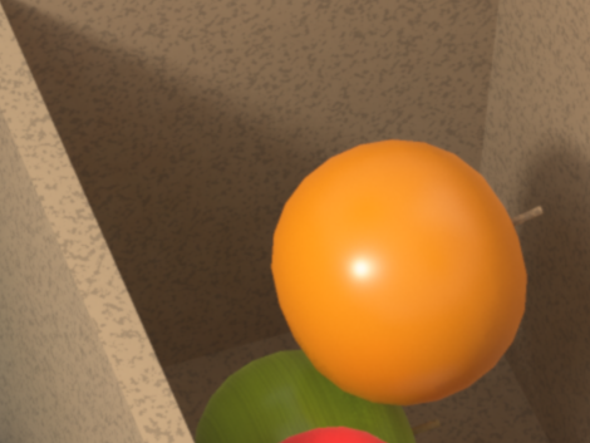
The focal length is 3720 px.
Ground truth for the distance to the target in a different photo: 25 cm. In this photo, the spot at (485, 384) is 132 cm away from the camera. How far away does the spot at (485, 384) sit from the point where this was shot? 132 cm
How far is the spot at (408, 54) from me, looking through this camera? 124 cm
